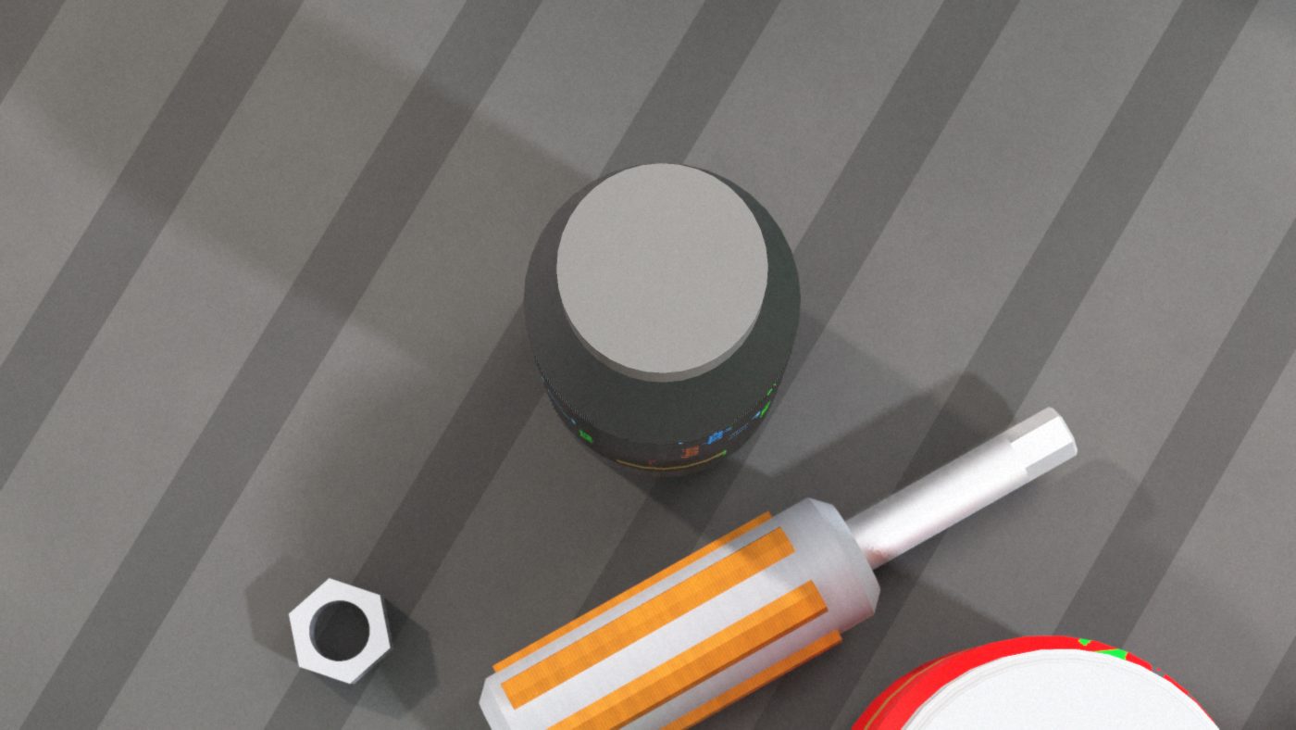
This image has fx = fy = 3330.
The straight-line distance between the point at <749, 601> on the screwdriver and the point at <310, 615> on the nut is 7.7 cm.
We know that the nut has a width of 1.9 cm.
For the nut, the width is 1.9 cm.
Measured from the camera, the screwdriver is 56.2 cm away.
